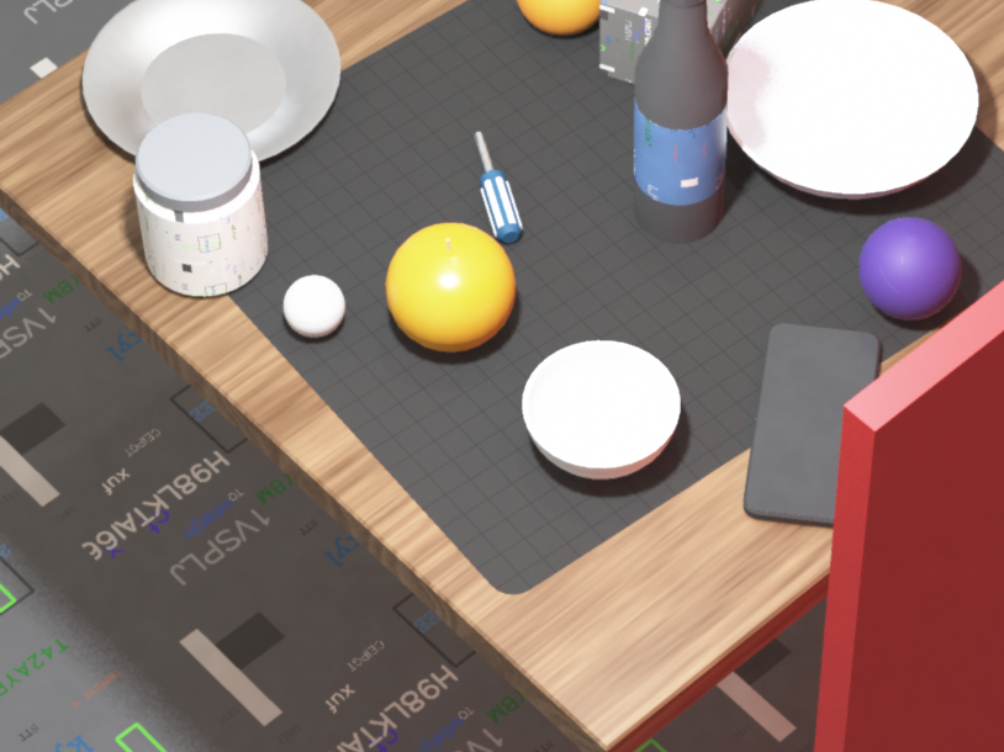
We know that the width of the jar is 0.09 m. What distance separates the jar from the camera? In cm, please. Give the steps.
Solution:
Real size ≈ 9.0 cm (given)
Edges: (138, 212), (262, 196)
Size in pixels = √((262 - 138)² + (212 - 196)²) = 125 px
Focal length ≈ 3590 px
Depth = focal length · real size / size in pixels = 3590 · 9.0 / 125 = 258.5 cm
